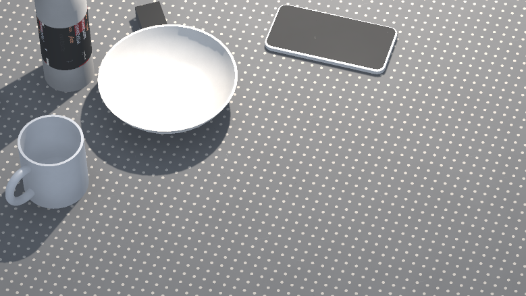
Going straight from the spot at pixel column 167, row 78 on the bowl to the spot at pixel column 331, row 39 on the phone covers 0.2 meters.
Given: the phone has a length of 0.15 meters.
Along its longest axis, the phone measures 0.15 meters.
